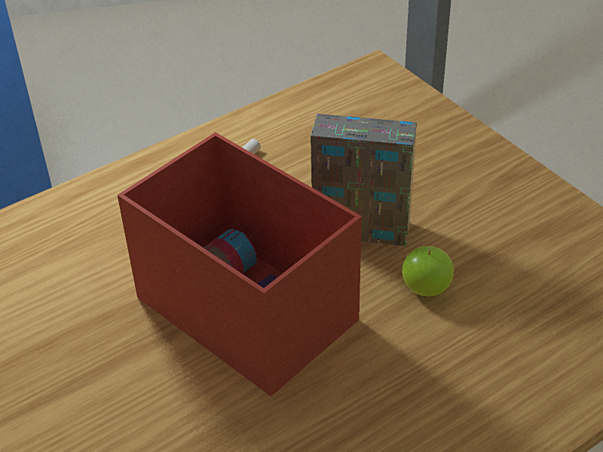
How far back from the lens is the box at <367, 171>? About 1.59 m from the camera.
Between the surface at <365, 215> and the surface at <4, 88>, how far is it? 1.18 m
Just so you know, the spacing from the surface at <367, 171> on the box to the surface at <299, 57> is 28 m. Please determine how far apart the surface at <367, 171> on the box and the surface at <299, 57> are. I think there's been a mix-up: it looks like 2.13 m, not 28 m.
